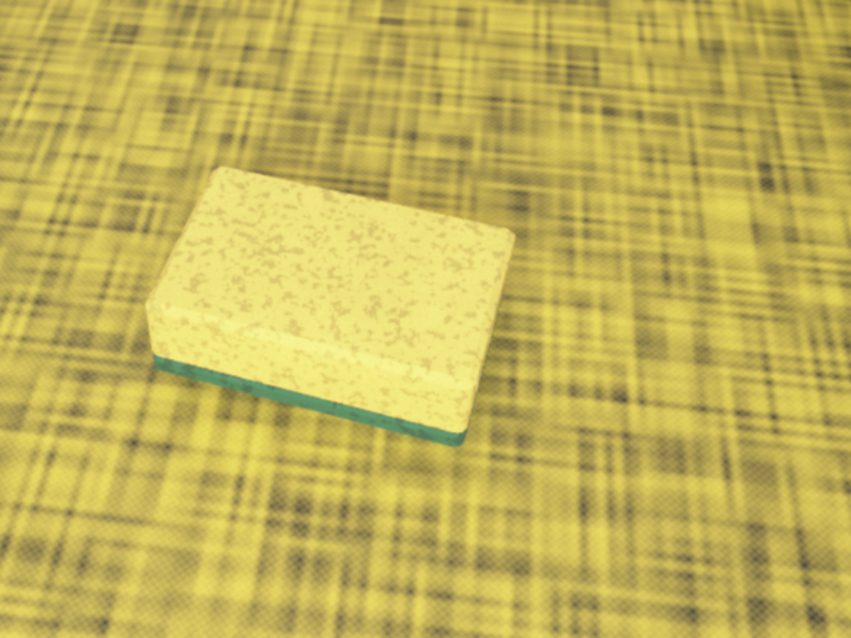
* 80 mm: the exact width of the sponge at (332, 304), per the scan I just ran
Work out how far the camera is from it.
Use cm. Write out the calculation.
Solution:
Real span = 8.0 cm (from the question)
Opposite edges: (297, 405), (352, 194)
Span in the image = sqrt((352 - 297)**2 + (405 - 194)**2) = 218 px
Focal length ~ 1210 px
Depth = focal length * real span / span in the image = 1210 * 8.0 / 218 = 44.4 cm
